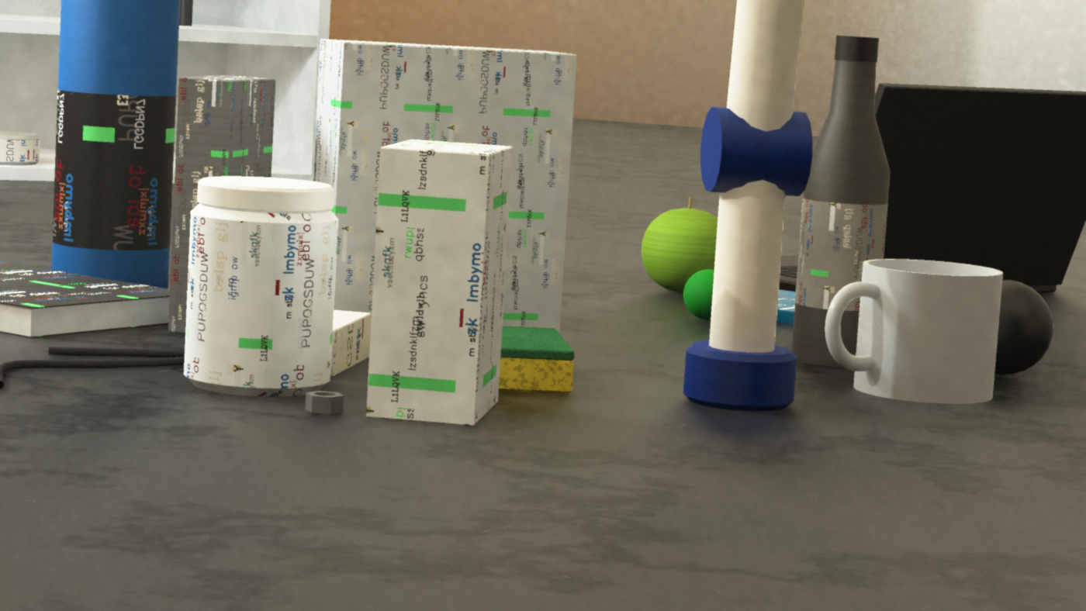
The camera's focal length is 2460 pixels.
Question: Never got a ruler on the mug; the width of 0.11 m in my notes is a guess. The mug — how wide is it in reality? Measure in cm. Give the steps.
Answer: Depth ≈ 159.9 cm
Edge pixels: (825, 323), (997, 337)
Apparent size = sqrt((997 - 825)^2 + (337 - 323)^2) = 173 px
True size = depth * apparent size / focal length = 159.9 * 173 / 2460 = 11.2 cm
